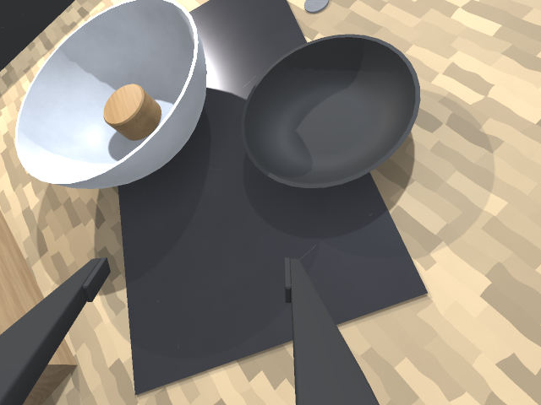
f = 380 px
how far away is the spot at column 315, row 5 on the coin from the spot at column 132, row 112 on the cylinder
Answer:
202 mm
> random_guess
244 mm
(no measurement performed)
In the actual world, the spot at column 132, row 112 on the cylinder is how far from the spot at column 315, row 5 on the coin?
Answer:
202 mm
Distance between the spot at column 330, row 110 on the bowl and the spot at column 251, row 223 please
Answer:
111 mm
